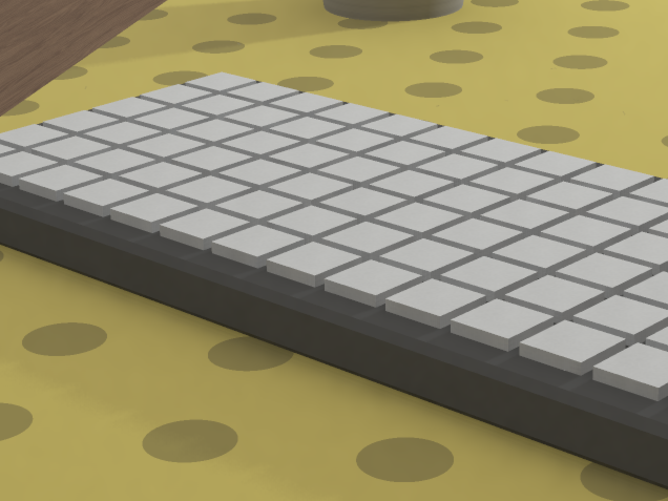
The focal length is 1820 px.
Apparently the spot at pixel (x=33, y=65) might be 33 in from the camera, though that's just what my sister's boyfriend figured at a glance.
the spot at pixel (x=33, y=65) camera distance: 147.8 in.
